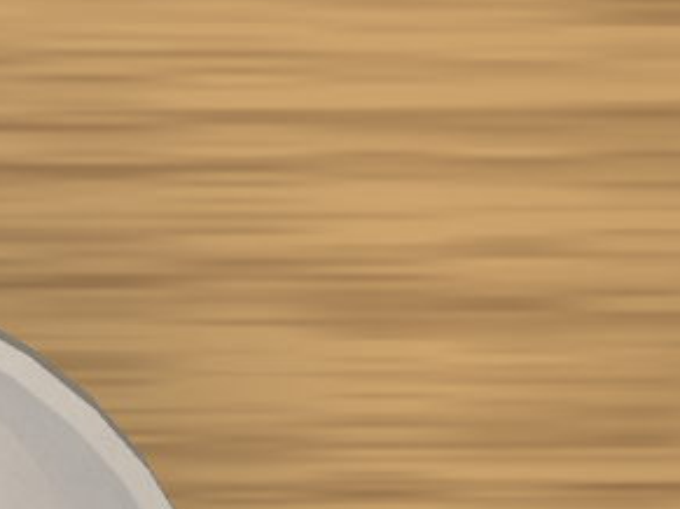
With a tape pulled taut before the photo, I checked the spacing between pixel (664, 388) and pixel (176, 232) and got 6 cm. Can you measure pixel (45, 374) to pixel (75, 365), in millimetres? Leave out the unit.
32
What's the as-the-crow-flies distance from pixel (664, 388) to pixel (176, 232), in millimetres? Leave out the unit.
60
